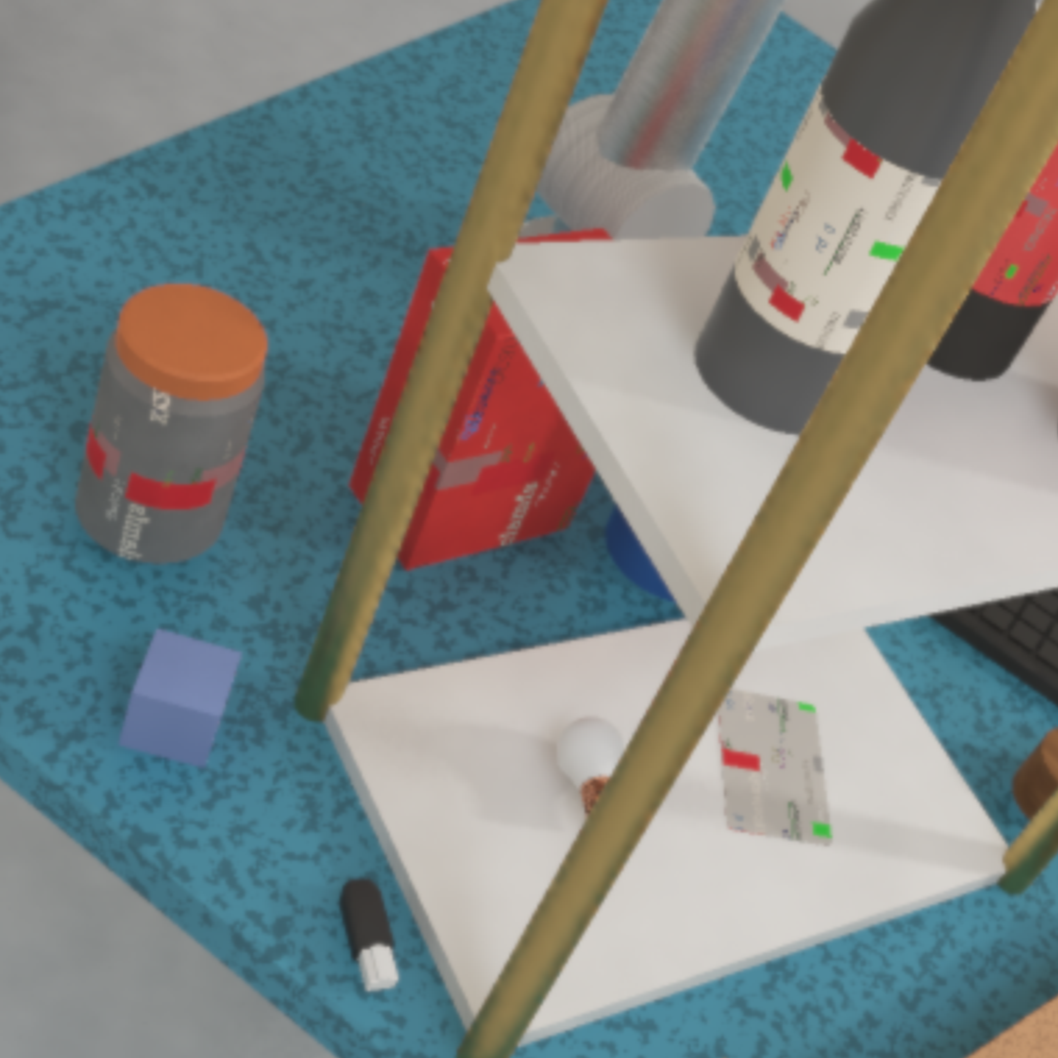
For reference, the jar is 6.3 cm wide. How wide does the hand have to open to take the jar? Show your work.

Real size = 6.3 cm (from the question)
There's nothing to calculate: the width is 6.3 cm.
